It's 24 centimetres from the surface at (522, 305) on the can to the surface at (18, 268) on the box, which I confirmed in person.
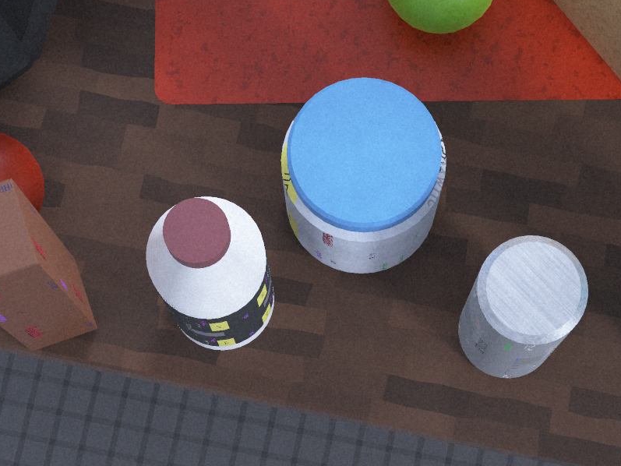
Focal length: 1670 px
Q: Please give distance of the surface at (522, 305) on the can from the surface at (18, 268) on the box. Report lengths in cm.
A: 24 centimetres
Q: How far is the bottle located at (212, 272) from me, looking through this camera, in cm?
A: Approx. 79 centimetres
